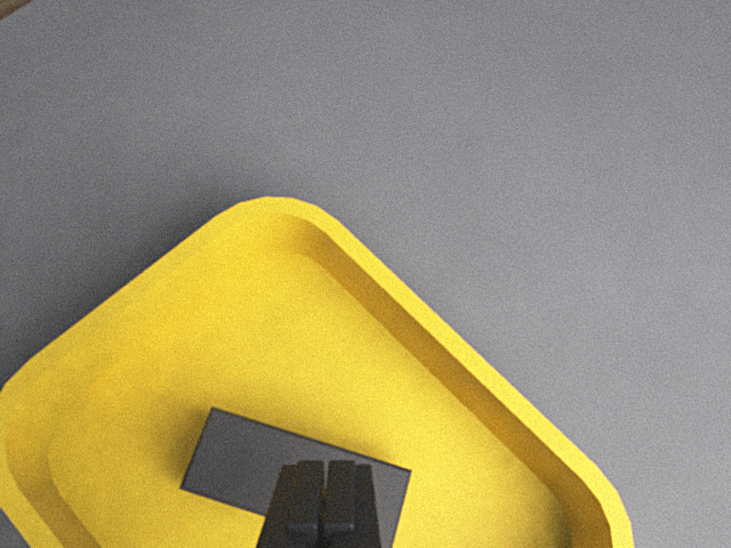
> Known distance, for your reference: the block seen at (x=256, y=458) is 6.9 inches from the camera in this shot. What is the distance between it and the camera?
6.9 inches
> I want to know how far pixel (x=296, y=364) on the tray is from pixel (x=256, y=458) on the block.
approximately 1.5 inches
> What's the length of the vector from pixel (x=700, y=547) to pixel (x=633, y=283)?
approximately 3.5 inches
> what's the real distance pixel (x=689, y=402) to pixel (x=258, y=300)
approximately 5.9 inches
